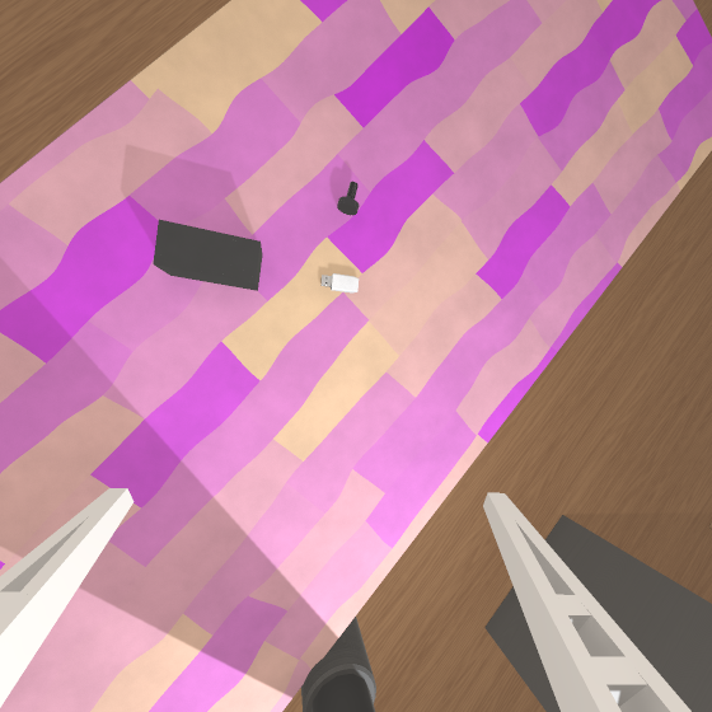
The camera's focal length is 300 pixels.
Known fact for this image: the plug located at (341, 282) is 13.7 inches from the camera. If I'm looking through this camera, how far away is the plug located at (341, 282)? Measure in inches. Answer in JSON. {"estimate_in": 13.7}
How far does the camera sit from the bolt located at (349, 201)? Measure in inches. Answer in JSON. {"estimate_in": 13.1}
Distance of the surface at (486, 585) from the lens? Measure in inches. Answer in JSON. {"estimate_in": 50.3}
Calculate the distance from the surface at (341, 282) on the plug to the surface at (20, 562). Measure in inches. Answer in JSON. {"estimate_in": 12.4}
